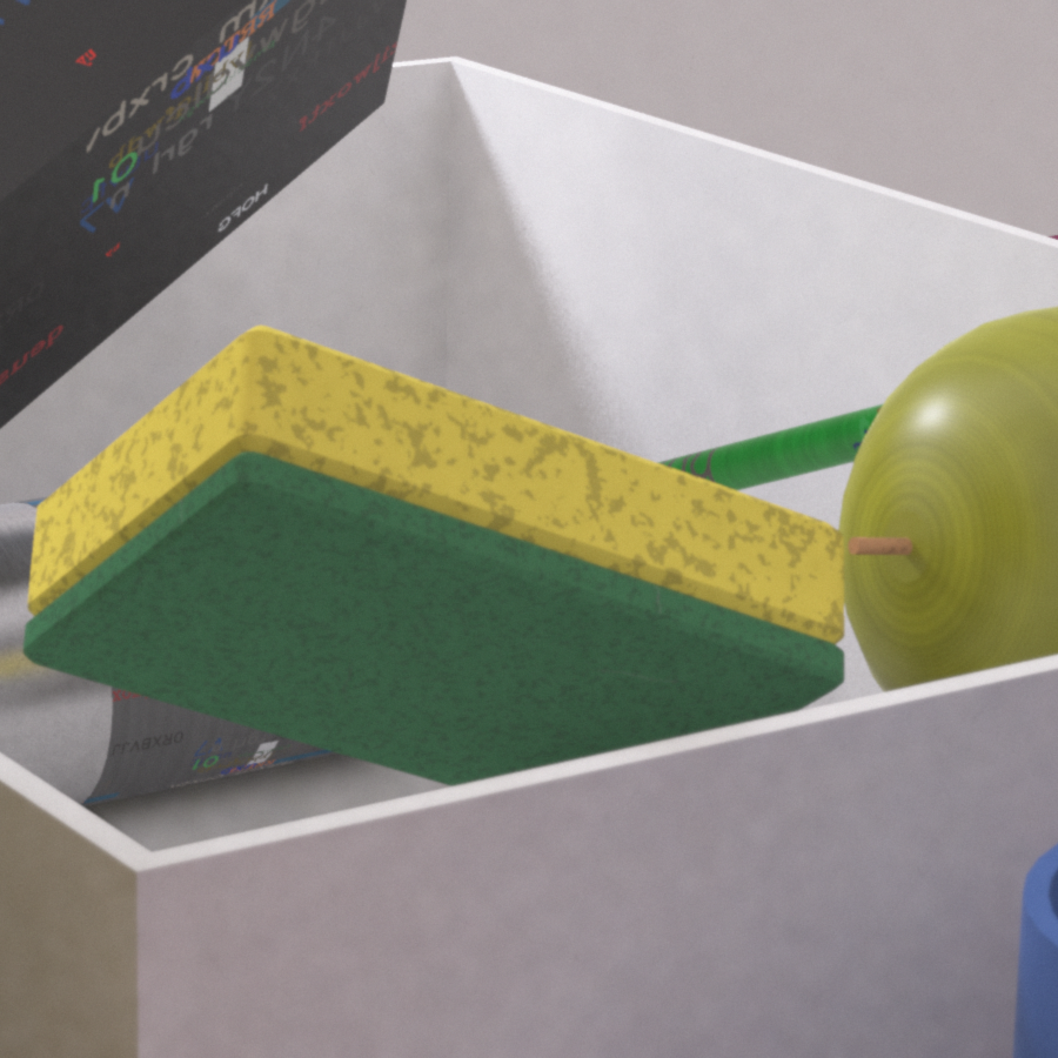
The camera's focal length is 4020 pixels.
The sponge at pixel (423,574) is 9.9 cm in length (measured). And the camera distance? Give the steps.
True size = 9.9 cm (given)
Endpoints: (76, 473), (827, 693)
Size in pixels = sqrt((827 - 76)^2 + (693 - 473)^2) = 783 px
Distance = focal length * true size / size in pixels = 4020 * 9.9 / 783 = 50.8 cm
